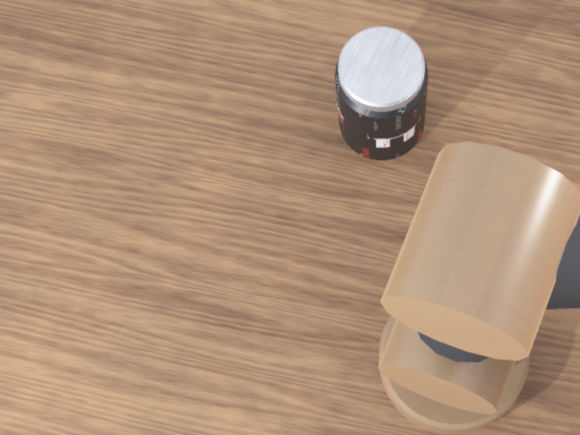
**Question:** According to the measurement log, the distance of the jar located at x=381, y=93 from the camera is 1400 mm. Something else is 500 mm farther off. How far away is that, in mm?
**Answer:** 1900 mm.

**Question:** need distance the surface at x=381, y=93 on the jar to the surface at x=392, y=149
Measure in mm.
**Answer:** 118 mm.

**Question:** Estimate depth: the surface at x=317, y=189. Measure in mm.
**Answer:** 1539 mm.

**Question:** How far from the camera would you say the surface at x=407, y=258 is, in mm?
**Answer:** 1036 mm.

